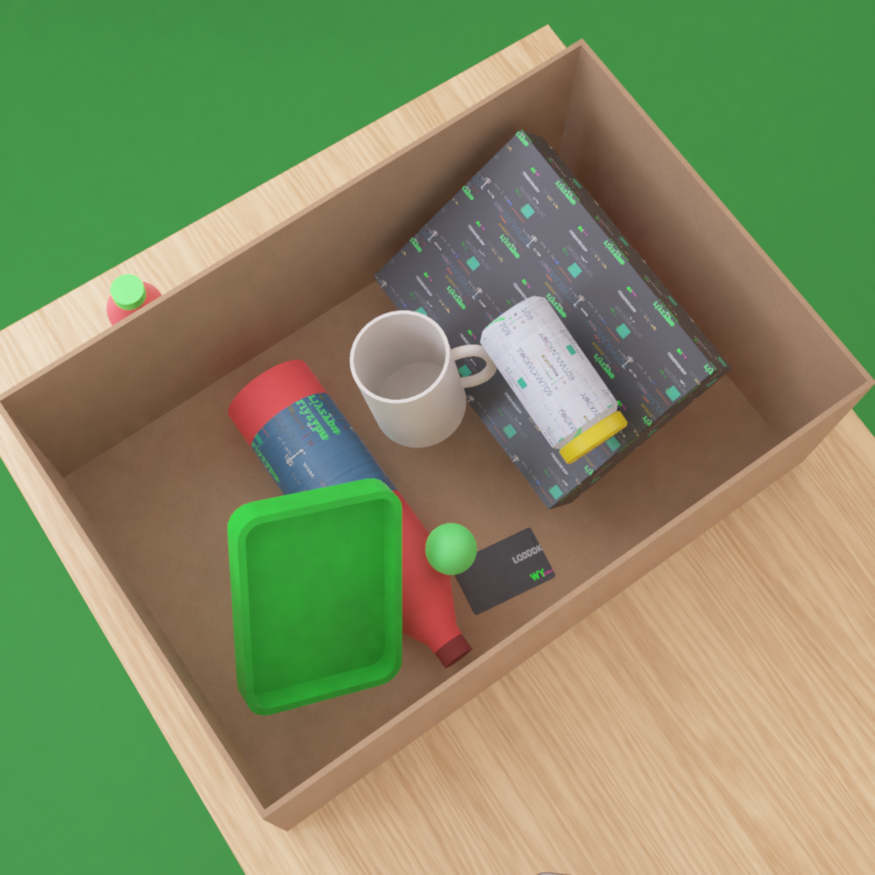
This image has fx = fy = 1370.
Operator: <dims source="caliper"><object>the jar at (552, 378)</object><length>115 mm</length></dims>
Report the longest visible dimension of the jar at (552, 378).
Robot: 115 mm.
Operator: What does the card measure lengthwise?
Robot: About 73 mm.
